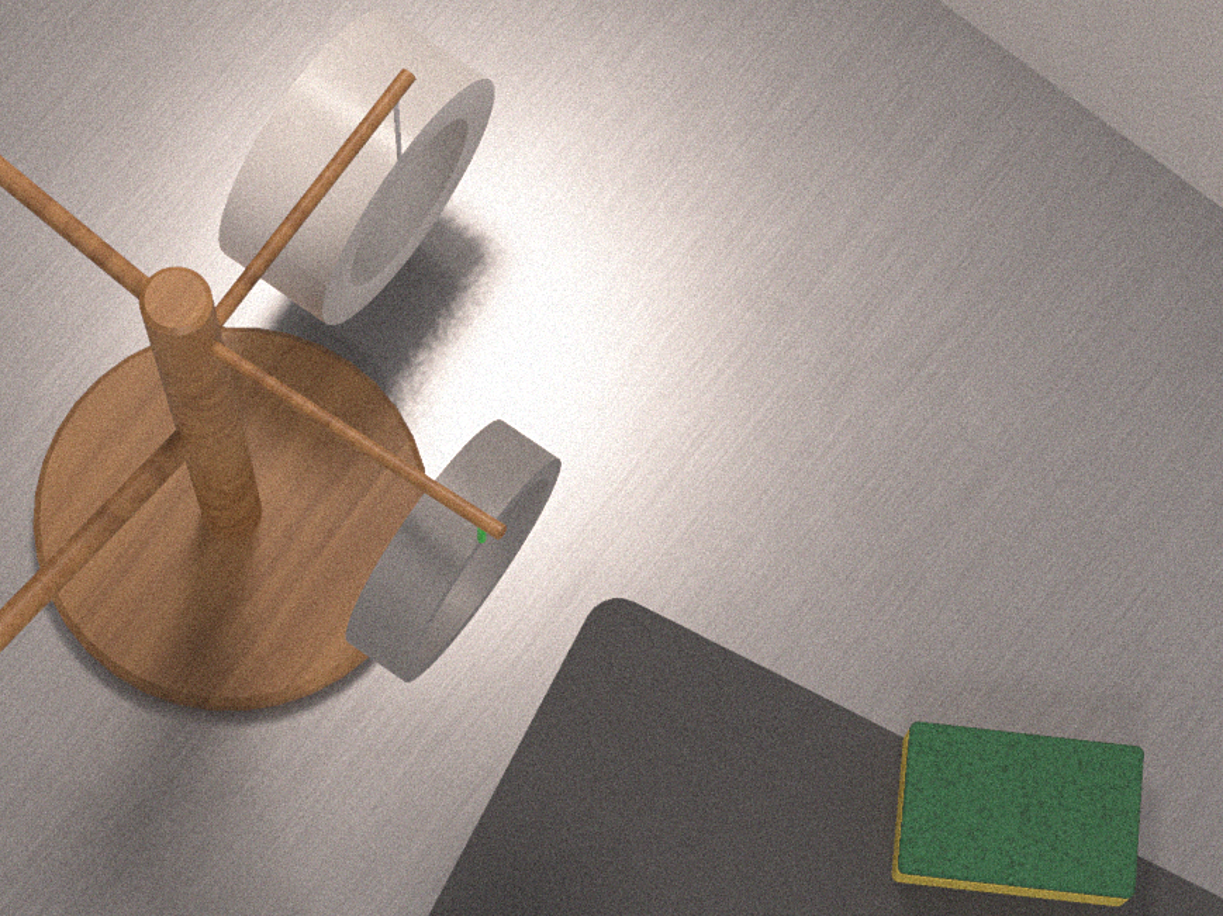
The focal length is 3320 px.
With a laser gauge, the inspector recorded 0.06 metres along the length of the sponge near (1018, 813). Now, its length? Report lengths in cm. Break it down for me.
Real size ≈ 6.0 cm (as stated)
Answer: 6.0 cm
